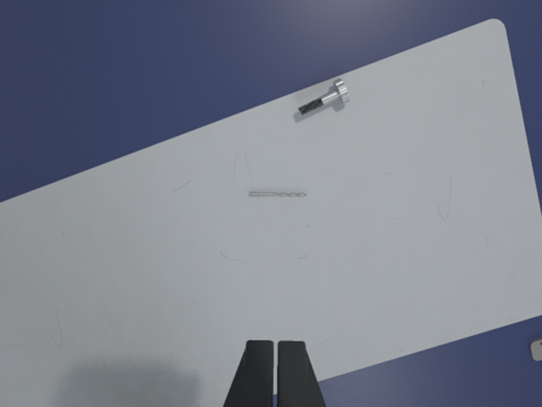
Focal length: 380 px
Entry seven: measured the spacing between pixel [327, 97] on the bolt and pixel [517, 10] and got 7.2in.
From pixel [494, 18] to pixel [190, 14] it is 10.6in.
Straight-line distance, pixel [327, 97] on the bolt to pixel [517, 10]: 7.2in.
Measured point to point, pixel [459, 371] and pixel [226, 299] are 10.8in apart.
